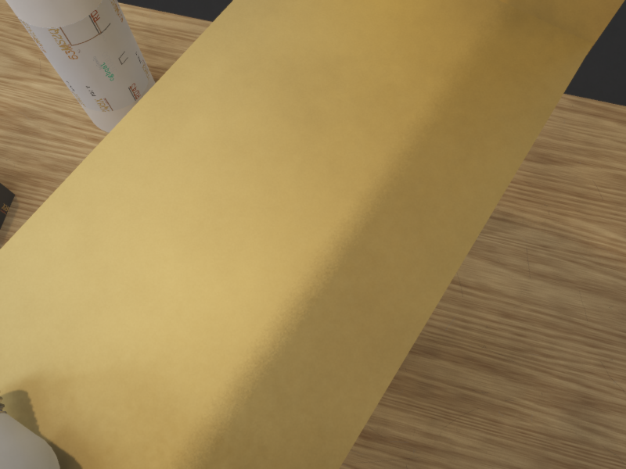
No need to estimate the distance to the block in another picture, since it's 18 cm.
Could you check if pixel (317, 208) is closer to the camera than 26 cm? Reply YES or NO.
YES.
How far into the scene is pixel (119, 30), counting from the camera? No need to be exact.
Around 44 cm.
